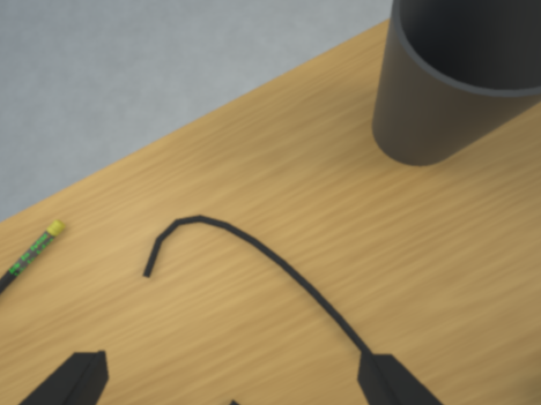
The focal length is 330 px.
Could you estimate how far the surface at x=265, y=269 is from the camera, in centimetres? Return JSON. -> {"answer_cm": 22.8}
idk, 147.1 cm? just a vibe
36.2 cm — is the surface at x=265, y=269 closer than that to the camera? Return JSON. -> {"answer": true}
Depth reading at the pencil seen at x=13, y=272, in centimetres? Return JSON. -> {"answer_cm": 22.9}
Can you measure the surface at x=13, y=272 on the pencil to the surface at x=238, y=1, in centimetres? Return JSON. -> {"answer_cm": 128.1}
